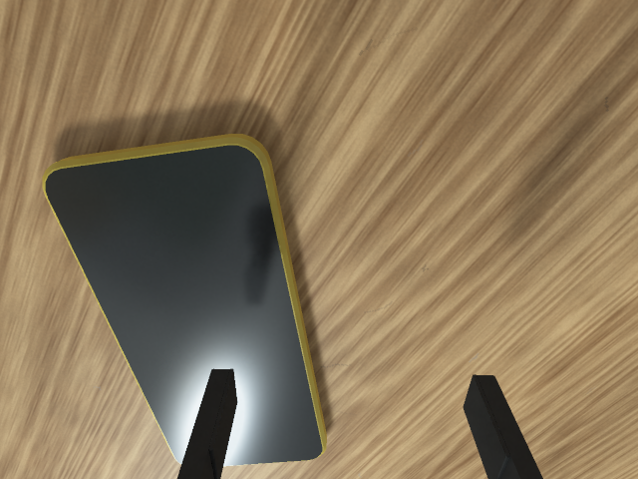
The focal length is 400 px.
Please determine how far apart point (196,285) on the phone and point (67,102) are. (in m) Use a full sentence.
Measured in 3D, the distance from point (196,285) on the phone to point (67,102) is 0.07 metres.
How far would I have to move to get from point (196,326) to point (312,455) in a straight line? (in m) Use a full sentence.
A straight line from point (196,326) to point (312,455) would be 0.087 metres long.
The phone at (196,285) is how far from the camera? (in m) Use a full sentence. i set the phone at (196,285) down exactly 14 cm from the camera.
The phone at (196,285) sits 0.14 metres from the camera.
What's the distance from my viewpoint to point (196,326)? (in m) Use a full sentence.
Seen from the camera, point (196,326) lies at a depth of 0.149 metres.
